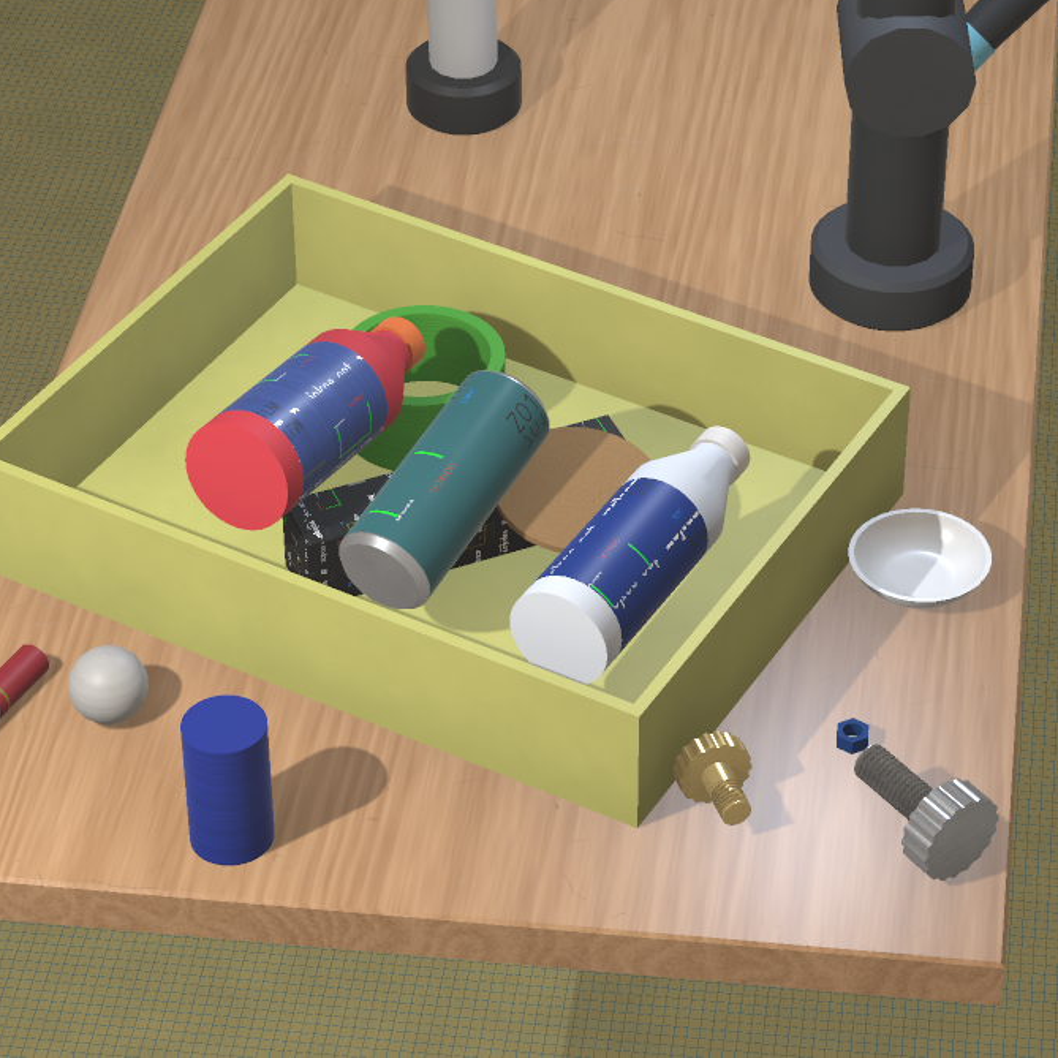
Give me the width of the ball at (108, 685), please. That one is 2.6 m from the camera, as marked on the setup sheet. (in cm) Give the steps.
Depth ≈ 260.0 cm (your figure)
Edges: (80, 712), (136, 656)
Span in pixels = sqrt((136 - 80)^2 + (712 - 656)^2) = 79 px
Focal length ≈ 3770 px
True span = depth * span in pixels / focal length = 260.0 * 79 / 3770 = 5.4 cm
